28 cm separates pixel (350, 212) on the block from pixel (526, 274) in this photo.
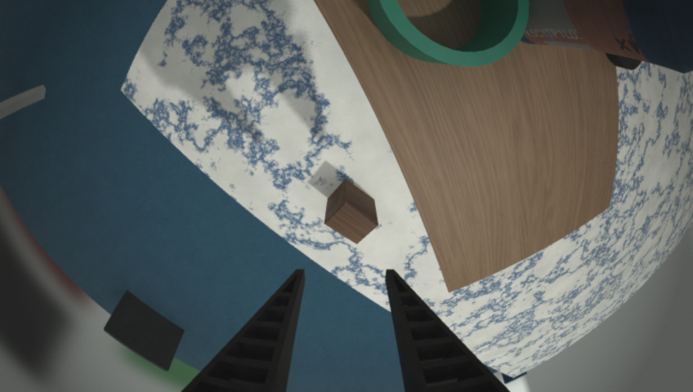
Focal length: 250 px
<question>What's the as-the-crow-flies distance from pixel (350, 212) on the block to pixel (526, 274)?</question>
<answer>28 cm</answer>
